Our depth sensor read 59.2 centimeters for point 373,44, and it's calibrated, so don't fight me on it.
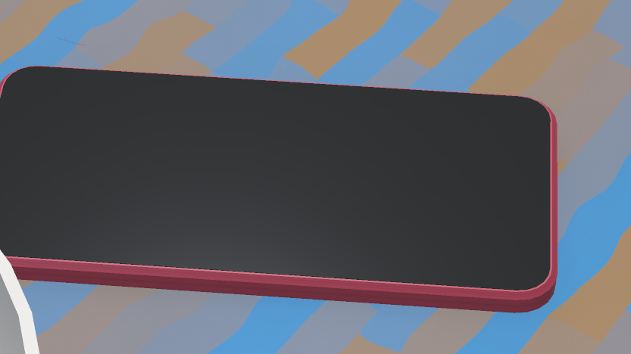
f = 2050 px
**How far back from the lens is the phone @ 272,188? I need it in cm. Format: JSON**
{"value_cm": 54}

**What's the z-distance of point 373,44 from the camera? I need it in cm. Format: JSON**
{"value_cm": 59.2}

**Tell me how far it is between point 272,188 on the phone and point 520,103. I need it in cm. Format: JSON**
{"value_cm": 7.6}

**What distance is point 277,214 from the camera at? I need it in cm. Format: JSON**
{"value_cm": 53.4}

